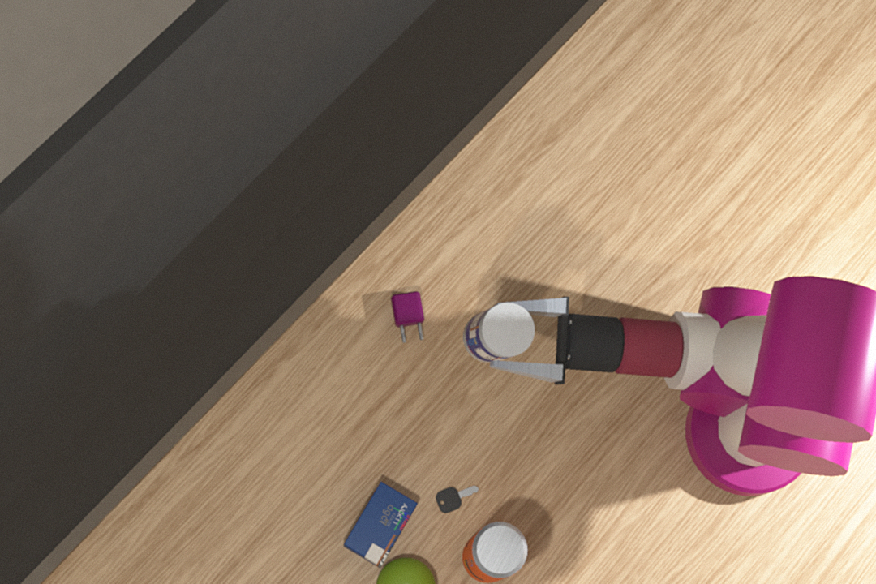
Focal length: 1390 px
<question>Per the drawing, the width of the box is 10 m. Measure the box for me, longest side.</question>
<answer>Roughly 0.07 m.</answer>
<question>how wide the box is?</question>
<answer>About 0.04 m, going by the photo. Is 10 m a typo?</answer>
